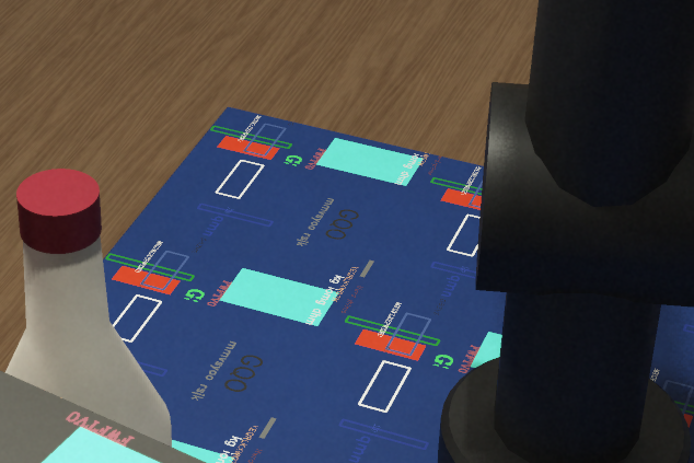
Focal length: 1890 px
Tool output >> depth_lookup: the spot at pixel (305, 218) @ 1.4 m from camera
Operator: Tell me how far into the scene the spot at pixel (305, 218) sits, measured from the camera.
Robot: Measured from the camera, the spot at pixel (305, 218) is 1.4 m away.
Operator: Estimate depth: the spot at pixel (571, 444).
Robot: The spot at pixel (571, 444) sits 1.113 m from the camera.
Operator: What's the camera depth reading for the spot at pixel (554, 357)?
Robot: Seen from the camera, the spot at pixel (554, 357) lies at a depth of 1.08 m.
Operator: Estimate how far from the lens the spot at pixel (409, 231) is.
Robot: The spot at pixel (409, 231) sits 1.391 m from the camera.
